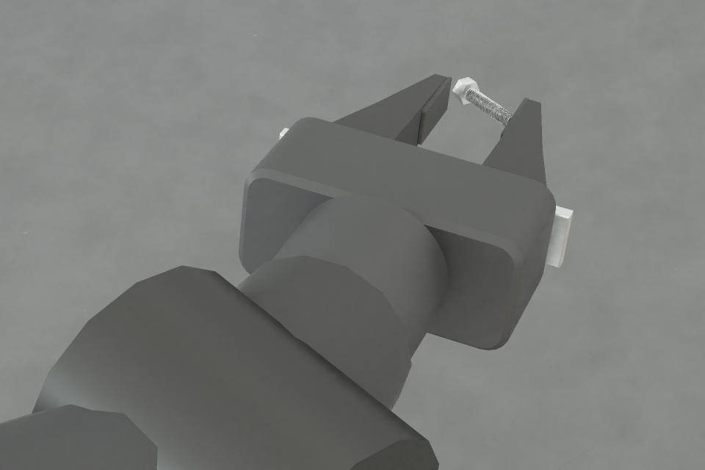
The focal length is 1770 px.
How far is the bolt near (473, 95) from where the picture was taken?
around 73.1 centimetres

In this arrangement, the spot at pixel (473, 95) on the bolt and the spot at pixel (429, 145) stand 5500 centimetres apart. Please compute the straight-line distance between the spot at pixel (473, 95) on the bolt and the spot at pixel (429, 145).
That 5500 centimetres doesn't fit this picture. I'd estimate 135.7 centimetres.

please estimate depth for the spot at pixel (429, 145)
around 208.6 centimetres

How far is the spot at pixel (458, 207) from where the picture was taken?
around 61.4 centimetres

